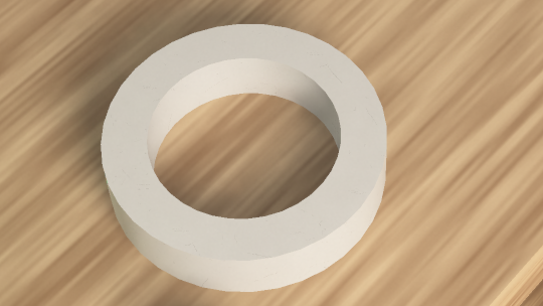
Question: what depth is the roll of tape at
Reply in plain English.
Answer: The camera sees the roll of tape at a depth of 539 millimetres.

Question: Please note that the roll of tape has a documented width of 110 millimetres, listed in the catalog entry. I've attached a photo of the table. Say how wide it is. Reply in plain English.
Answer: The width across the roll of tape works out to 110 millimetres.

